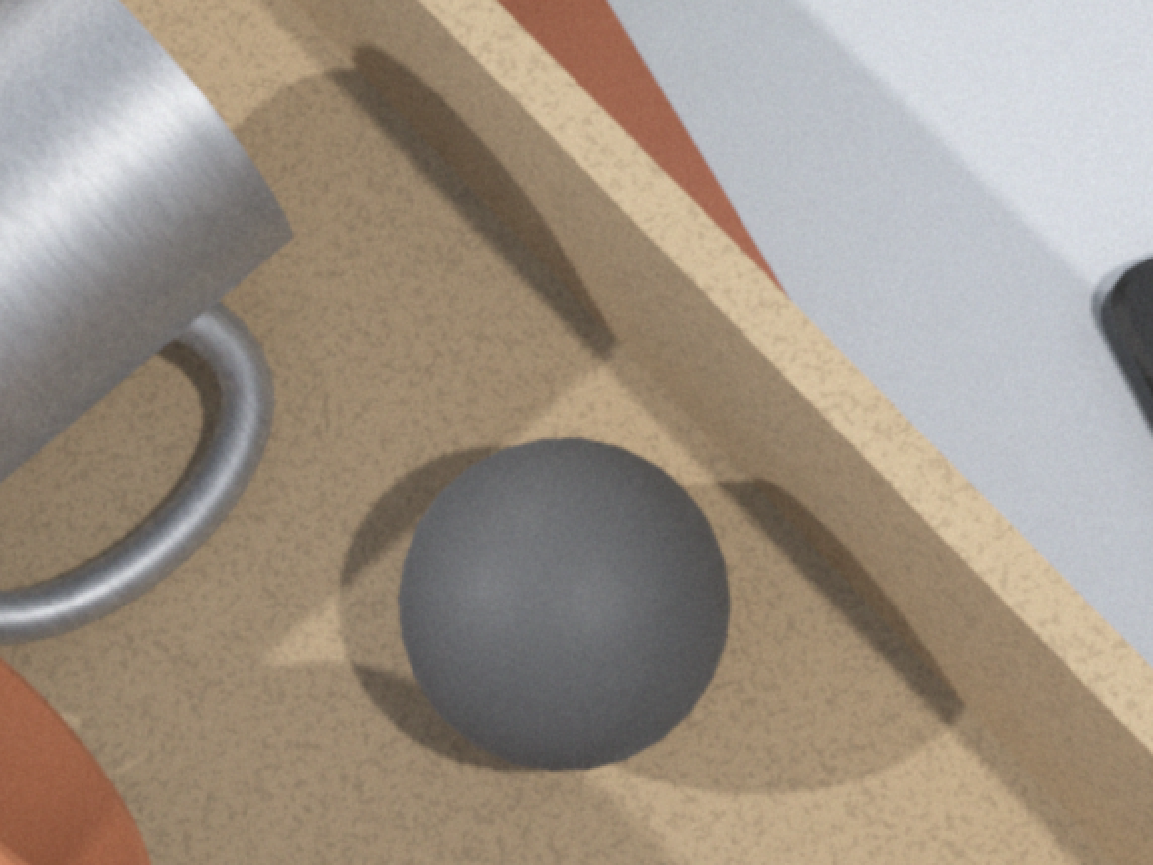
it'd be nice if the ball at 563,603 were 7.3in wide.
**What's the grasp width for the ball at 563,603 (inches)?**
2.2in

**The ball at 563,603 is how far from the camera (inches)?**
13.2in

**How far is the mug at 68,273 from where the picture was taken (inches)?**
13.3in

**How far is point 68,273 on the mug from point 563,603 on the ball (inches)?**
3.7in

